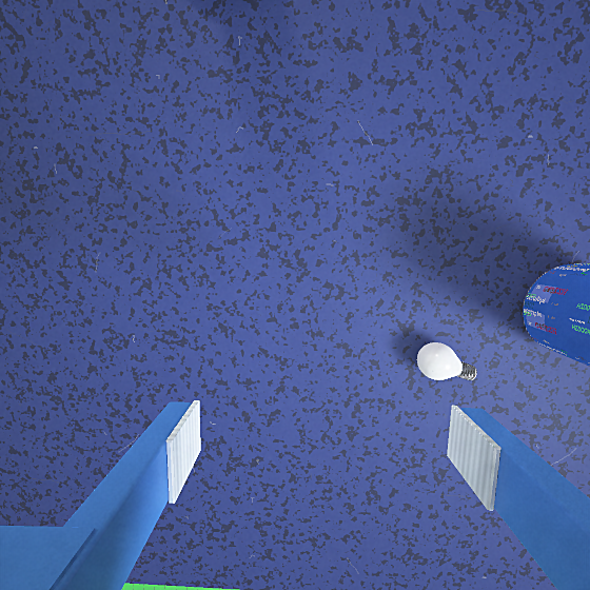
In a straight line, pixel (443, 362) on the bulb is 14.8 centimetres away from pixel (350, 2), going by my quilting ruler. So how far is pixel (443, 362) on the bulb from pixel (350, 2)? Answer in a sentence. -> I get 14.8 centimetres.
